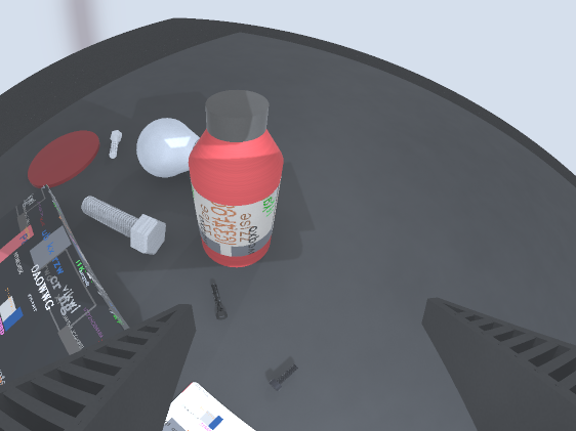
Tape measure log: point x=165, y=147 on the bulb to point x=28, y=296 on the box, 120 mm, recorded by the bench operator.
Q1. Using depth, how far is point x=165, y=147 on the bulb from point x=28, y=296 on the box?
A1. 120 mm

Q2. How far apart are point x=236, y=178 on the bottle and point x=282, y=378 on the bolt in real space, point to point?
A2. 90 mm

